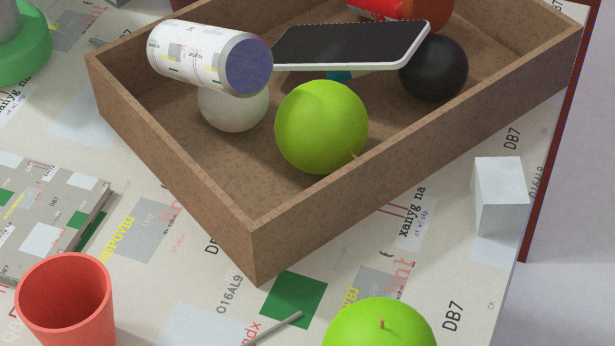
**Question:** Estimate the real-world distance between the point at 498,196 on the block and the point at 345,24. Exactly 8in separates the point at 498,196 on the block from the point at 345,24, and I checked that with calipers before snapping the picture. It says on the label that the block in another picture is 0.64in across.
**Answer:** 8in.

